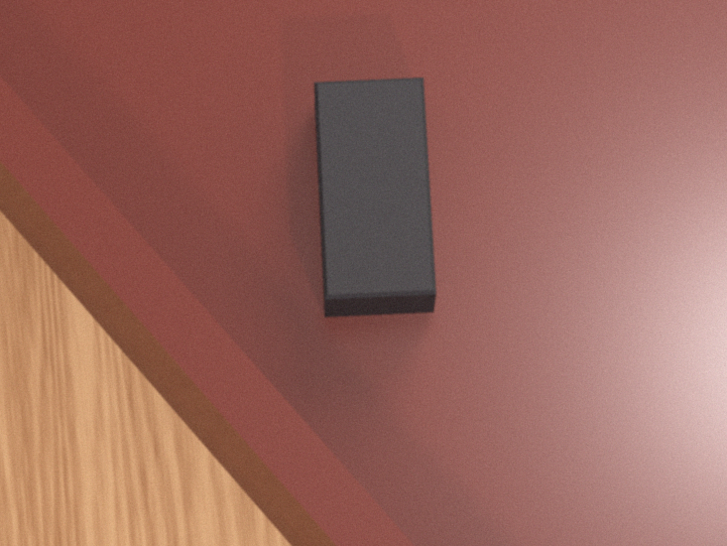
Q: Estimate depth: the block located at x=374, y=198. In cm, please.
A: 68.4 cm
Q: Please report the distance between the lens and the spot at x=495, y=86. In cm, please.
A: 71.3 cm
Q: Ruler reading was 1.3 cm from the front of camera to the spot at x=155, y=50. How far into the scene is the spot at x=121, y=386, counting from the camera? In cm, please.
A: 69.4 cm
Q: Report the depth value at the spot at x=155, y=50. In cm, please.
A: About 71.5 cm, going by the photo. Is 1.3 cm a typo?
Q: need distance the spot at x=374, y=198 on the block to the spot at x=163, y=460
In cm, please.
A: 8.4 cm
